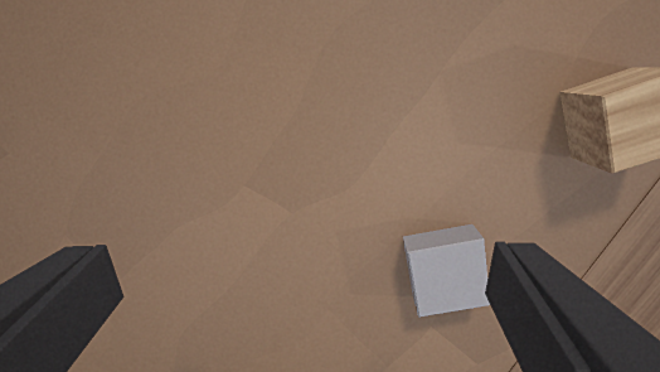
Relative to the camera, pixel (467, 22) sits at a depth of 15.3 centimeters.
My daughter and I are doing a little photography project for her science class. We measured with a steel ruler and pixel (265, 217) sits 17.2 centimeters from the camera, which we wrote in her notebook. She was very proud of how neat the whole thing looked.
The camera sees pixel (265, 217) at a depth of 17.2 centimeters.
